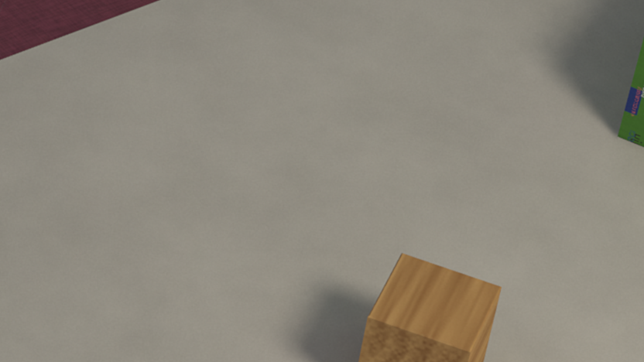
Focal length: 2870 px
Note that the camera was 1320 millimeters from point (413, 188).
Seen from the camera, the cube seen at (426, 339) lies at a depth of 1178 millimeters.
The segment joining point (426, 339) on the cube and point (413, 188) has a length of 155 millimeters.
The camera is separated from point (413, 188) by 1320 millimeters.
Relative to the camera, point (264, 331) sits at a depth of 1232 millimeters.
